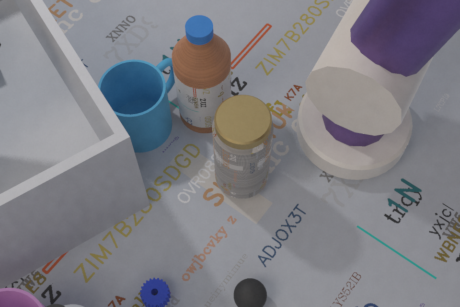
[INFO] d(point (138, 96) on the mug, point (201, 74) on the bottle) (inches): 6
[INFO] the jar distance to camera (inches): 26
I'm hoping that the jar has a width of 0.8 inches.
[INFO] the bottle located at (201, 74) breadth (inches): 2.5
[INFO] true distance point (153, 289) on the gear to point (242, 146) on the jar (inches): 7.6
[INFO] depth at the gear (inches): 28.1
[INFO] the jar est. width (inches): 2.4
